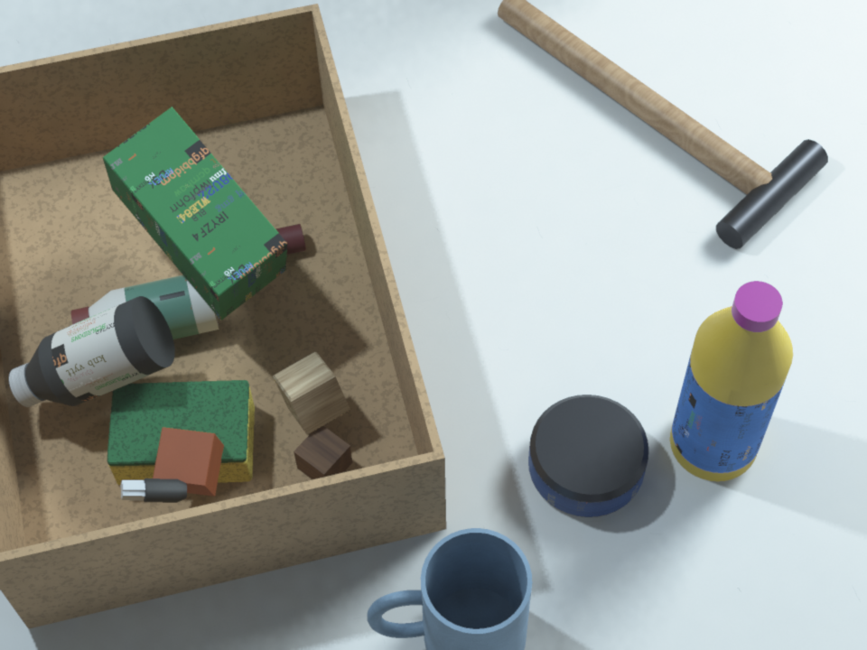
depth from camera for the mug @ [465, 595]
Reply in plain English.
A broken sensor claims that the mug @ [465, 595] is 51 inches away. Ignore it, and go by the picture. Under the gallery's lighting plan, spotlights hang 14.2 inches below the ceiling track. Maybe 43.2 inches.
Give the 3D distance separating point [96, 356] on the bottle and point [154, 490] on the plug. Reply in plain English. Somewhere around 4.4 inches.
